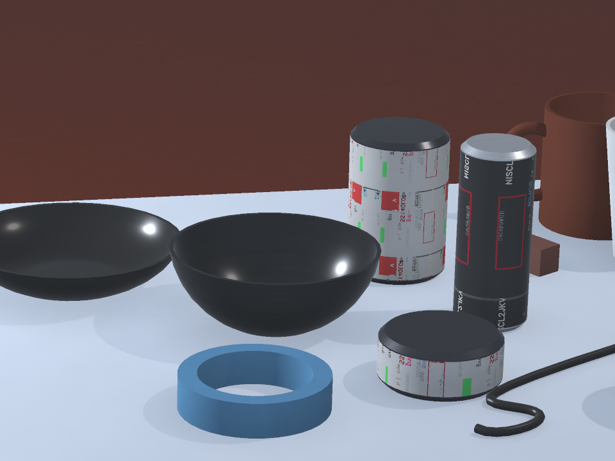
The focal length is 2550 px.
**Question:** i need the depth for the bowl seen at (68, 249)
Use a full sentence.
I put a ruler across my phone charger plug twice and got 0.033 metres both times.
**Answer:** The bowl seen at (68, 249) is at a depth of 1.92 metres.

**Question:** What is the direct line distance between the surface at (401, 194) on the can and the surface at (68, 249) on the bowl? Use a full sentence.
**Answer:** As the crow flies, the surface at (401, 194) on the can to the surface at (68, 249) on the bowl is 0.26 metres.

